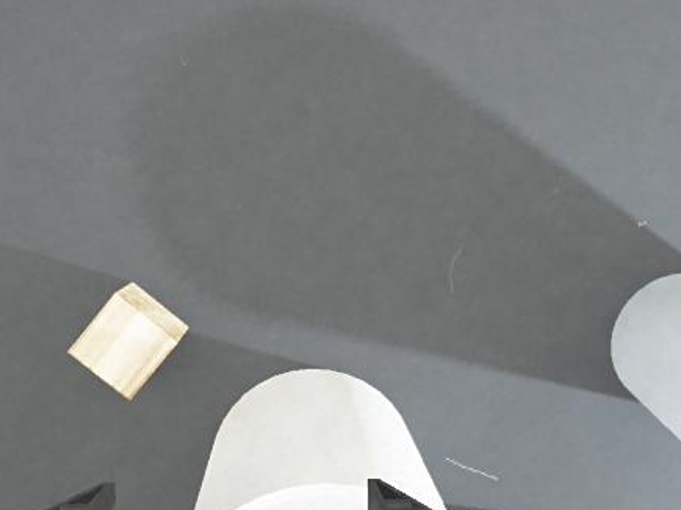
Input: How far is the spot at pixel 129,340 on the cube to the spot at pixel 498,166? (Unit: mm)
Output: 154 millimetres.
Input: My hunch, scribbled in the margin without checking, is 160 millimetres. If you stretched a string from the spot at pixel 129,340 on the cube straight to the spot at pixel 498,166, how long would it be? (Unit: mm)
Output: 154 millimetres.
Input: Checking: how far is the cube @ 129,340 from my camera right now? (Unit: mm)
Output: 229 millimetres.
